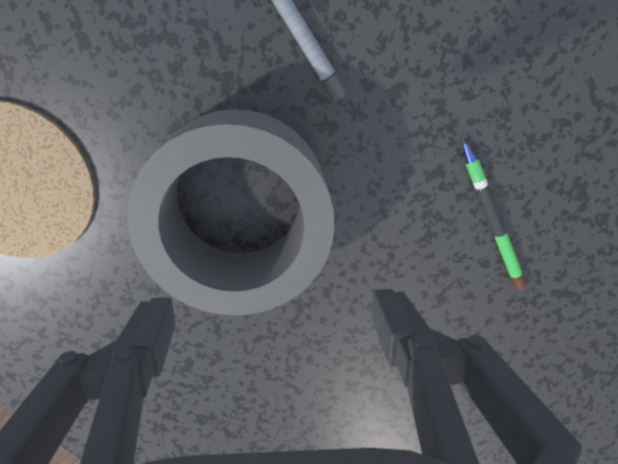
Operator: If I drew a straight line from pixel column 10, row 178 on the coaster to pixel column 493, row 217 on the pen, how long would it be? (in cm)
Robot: 29.4
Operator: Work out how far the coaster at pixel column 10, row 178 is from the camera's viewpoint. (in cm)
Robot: 25.6
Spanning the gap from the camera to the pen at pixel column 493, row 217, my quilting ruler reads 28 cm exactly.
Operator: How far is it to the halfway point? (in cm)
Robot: 14
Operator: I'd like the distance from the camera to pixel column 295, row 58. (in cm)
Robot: 24.2
